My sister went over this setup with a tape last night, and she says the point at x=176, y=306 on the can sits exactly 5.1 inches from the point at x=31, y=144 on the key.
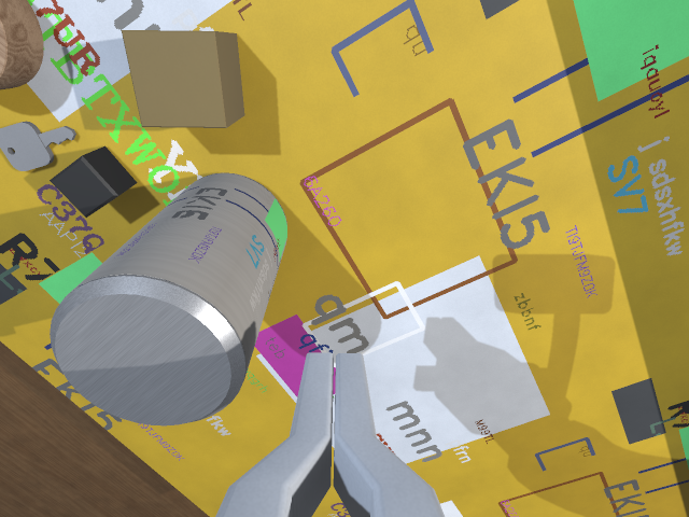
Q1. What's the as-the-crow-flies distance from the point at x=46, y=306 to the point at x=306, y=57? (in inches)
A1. Straight line: 7.1 inches.

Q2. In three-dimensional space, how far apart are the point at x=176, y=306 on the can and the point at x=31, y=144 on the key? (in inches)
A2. 5.1 inches, as you mentioned.

